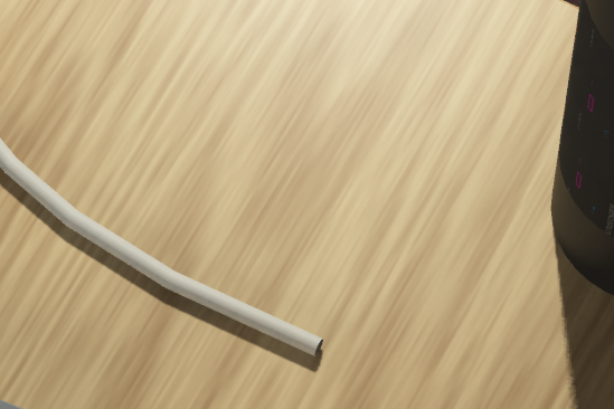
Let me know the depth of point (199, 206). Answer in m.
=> About 1.33 m
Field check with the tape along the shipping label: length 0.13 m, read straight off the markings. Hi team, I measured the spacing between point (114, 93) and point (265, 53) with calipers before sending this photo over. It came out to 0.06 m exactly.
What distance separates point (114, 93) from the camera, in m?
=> About 1.42 m
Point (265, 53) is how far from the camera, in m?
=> About 1.43 m
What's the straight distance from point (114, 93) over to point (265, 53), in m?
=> 0.06 m
